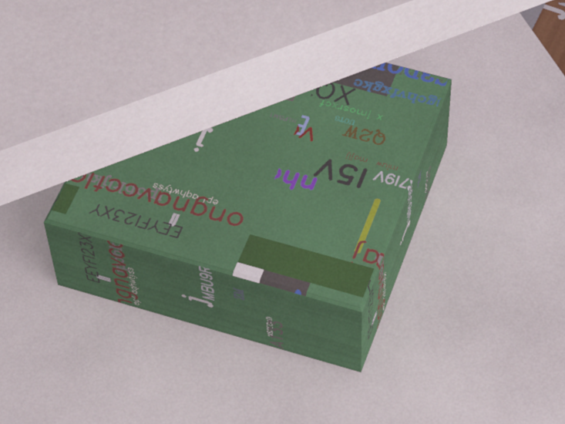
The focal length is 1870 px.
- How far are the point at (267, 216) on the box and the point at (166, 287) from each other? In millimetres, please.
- 31 millimeters
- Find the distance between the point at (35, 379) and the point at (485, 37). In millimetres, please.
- 159 millimeters
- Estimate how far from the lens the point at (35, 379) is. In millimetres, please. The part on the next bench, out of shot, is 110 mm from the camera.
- 459 millimeters
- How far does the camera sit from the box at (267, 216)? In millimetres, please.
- 450 millimeters
